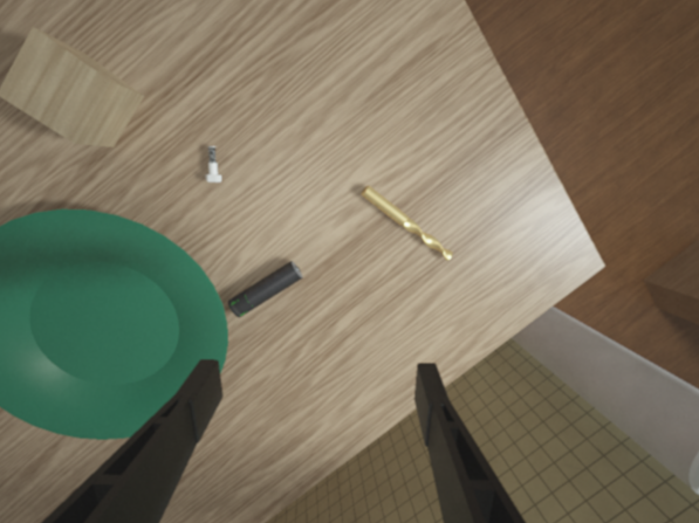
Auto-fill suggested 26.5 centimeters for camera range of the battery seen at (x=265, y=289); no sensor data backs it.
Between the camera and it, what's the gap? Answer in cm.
21.9 cm.

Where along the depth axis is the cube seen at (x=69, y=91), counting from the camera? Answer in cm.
15.8 cm.

